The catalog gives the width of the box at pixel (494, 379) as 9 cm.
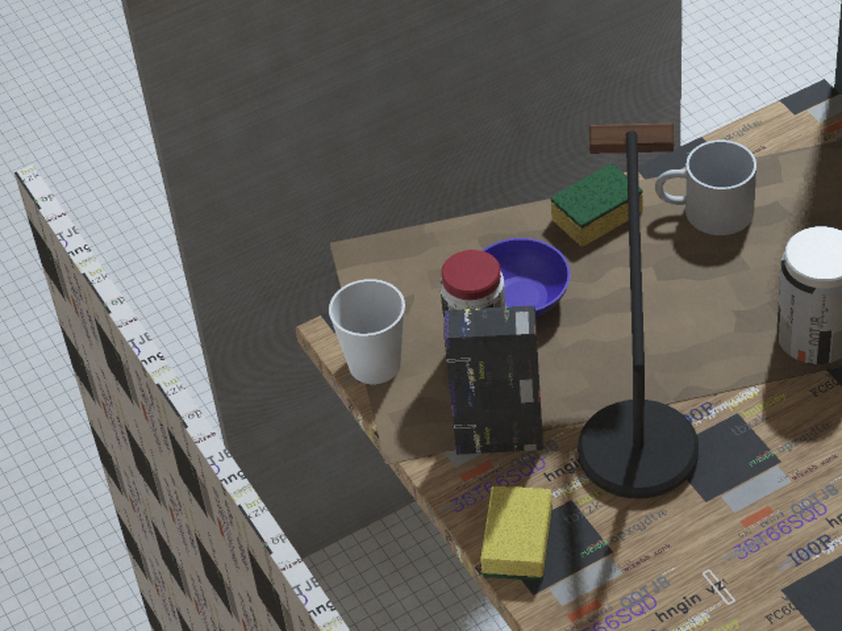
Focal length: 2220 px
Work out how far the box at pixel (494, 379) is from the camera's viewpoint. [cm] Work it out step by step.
True span ≈ 9.0 cm (given)
Opposite edges: (448, 382), (539, 377)
Span in the image = √((539 − 448)² + (382 − 377)²) = 91 px
Depth = focal length × true span ÷ span in the image = 2220 × 9.0 ÷ 91 = 219.6 cm
